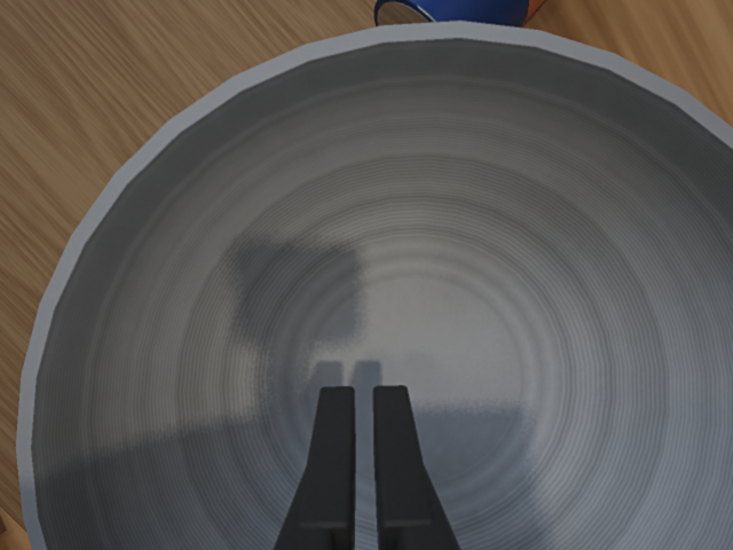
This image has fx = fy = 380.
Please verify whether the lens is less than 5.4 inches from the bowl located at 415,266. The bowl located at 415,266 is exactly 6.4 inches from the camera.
nope

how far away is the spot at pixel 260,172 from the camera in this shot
5 inches

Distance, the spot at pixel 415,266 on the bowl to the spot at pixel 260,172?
2.9 inches

